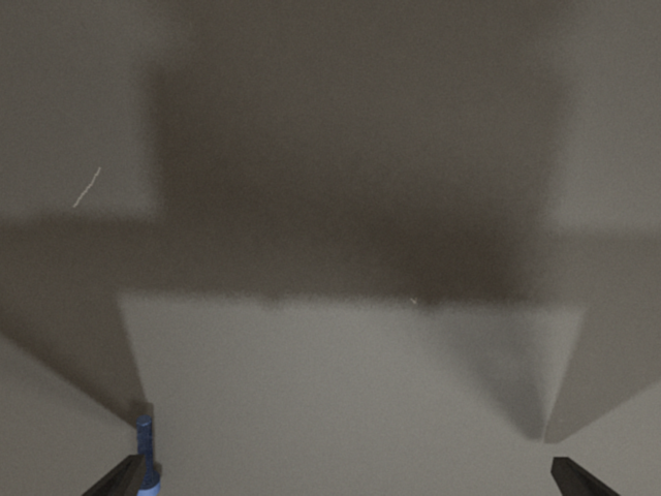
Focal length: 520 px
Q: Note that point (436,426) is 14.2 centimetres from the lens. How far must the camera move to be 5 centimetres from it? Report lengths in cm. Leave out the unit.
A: 9.2
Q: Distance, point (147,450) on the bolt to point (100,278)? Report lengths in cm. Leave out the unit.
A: 4.9
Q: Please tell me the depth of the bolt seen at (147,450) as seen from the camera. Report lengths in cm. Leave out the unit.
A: 13.8
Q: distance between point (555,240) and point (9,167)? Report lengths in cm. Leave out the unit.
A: 12.7
